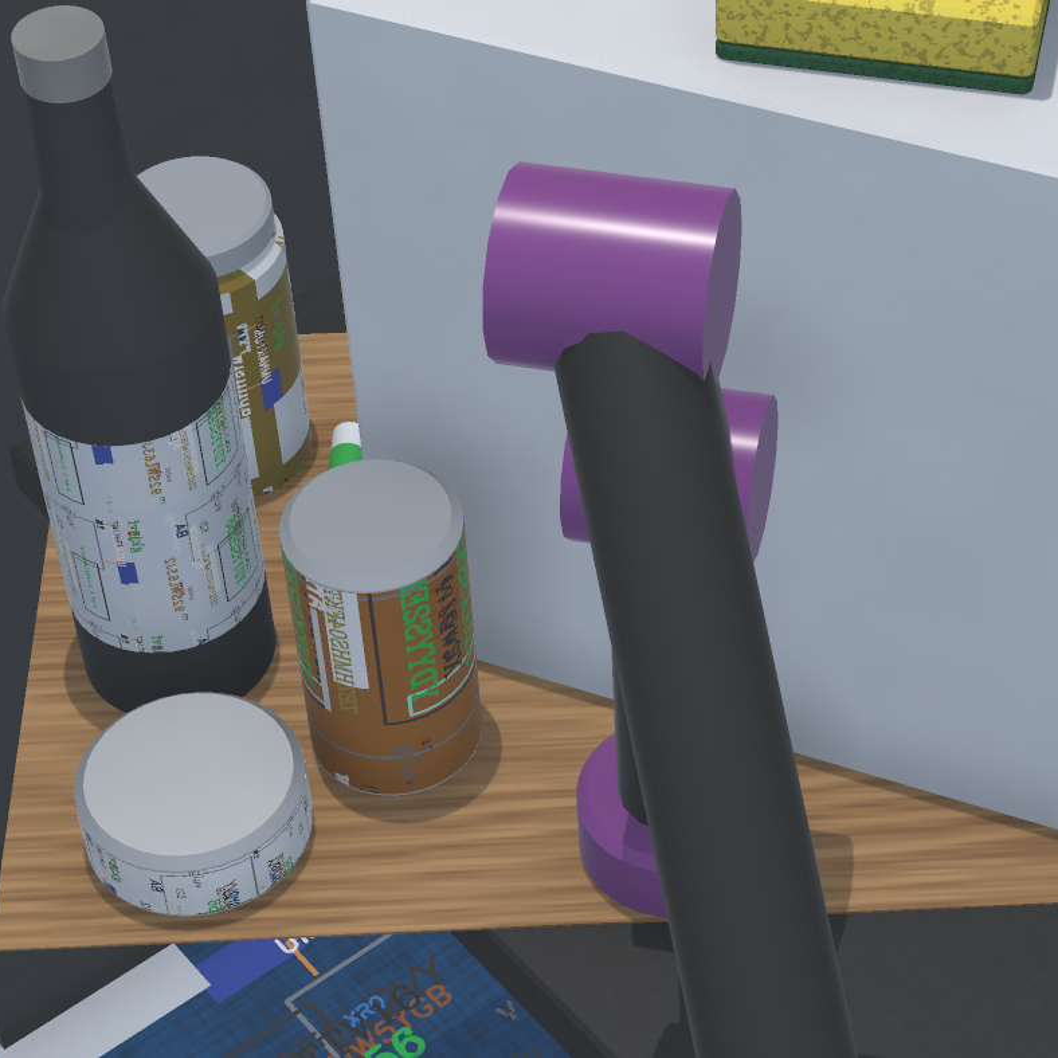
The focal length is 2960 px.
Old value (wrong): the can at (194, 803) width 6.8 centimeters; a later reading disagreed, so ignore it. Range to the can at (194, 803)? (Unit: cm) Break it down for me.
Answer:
Physical size ≈ 8.3 cm
Edges: (83, 831), (307, 775)
Apparent size = √((307 − 83)² + (831 − 775)²) = 231 px
Depth = focal length × physical size / apparent size = 2960 × 8.3 / 231 = 106.4 cm
